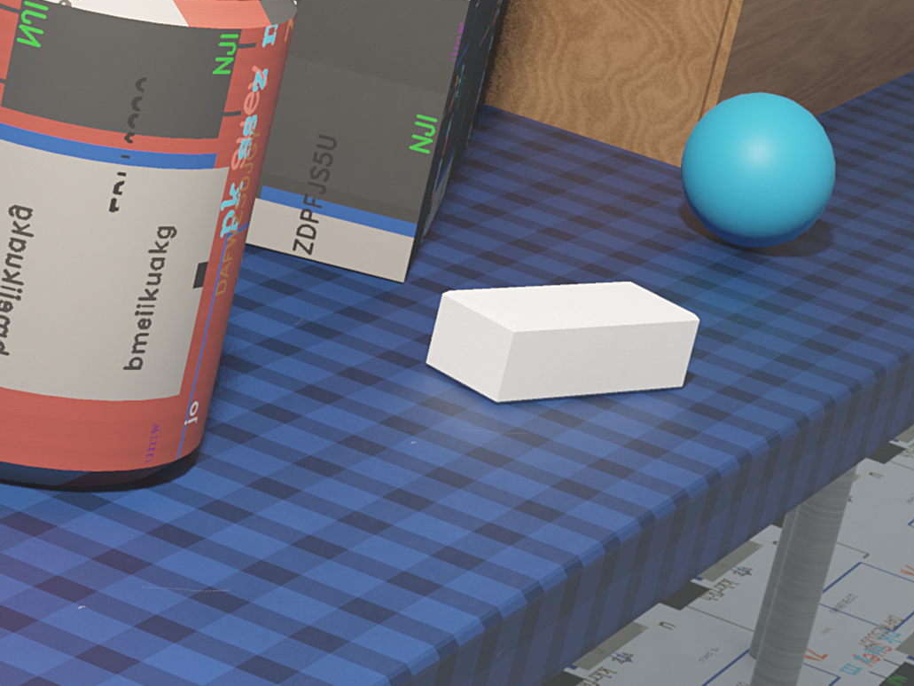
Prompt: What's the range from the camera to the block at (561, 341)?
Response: roughly 34.4 inches

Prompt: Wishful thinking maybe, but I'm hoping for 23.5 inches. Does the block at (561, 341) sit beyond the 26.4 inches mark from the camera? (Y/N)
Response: Y

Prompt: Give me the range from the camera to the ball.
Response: roughly 41.1 inches

